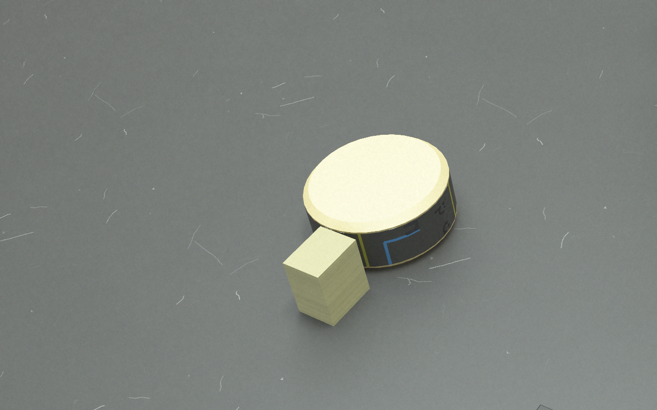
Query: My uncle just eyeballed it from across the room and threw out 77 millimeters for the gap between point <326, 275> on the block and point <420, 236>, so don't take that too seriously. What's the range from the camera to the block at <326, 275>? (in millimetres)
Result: 687 millimeters
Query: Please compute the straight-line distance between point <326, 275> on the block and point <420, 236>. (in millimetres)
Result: 64 millimeters
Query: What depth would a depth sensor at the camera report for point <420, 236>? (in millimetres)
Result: 718 millimeters
